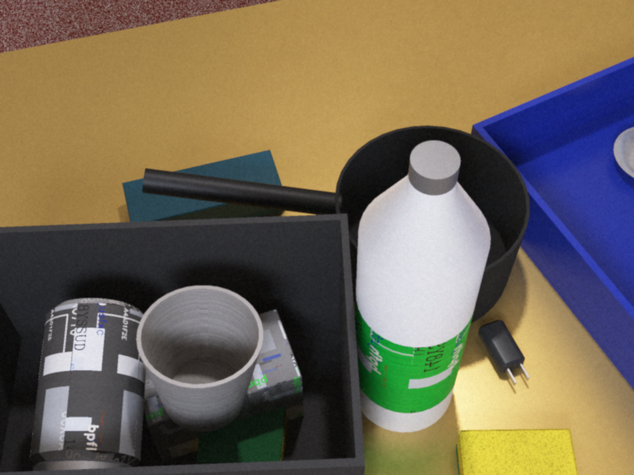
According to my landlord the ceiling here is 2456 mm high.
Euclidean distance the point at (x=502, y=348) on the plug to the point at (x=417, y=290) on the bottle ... 245 mm.
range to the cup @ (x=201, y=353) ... 712 mm.
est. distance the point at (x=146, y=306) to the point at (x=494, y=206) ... 342 mm.
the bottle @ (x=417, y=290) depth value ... 583 mm.
